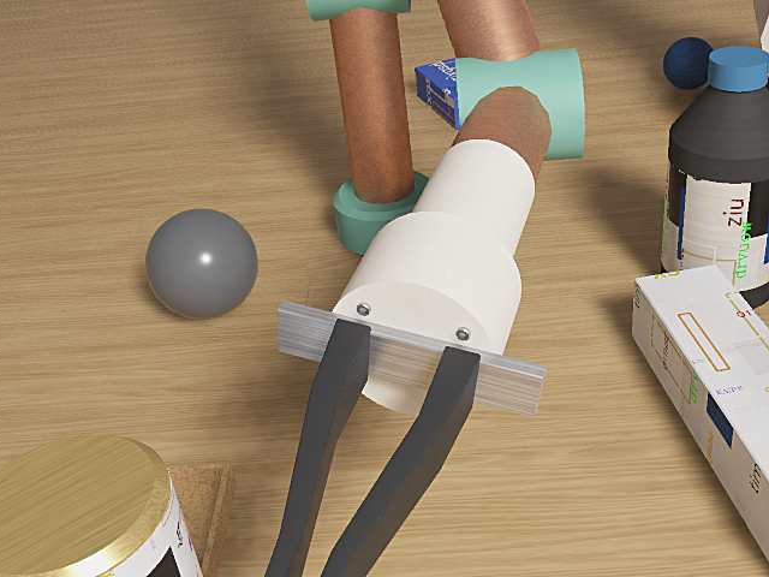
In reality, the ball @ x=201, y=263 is 64 millimetres wide.
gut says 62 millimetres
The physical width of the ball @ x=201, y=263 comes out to 64 millimetres.
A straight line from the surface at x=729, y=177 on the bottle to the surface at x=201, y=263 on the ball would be 292 millimetres long.
